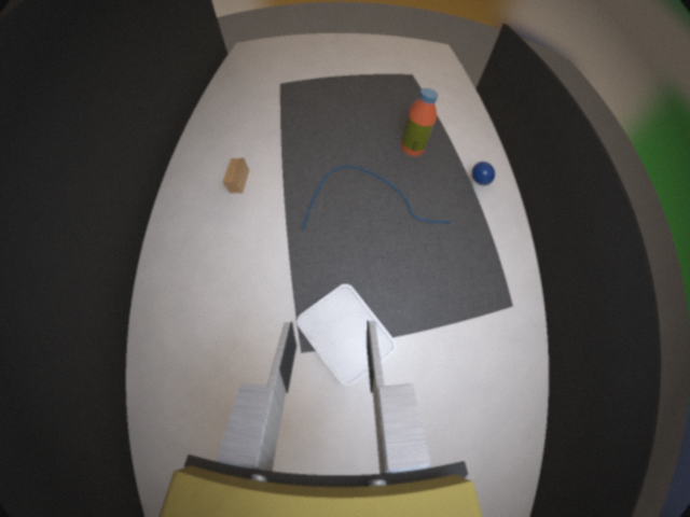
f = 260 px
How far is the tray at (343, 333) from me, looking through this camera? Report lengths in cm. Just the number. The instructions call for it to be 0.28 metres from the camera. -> 37.5
